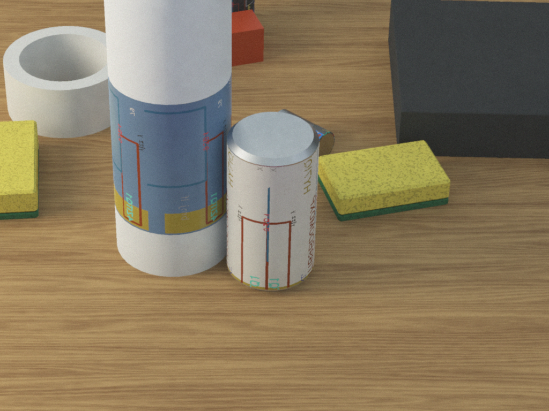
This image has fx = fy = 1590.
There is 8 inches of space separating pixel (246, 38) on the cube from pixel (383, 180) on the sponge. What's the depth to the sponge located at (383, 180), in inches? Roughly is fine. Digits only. 43
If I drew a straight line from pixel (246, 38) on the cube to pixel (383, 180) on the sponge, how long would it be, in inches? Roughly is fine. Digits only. 8
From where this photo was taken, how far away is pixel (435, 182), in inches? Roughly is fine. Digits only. 43
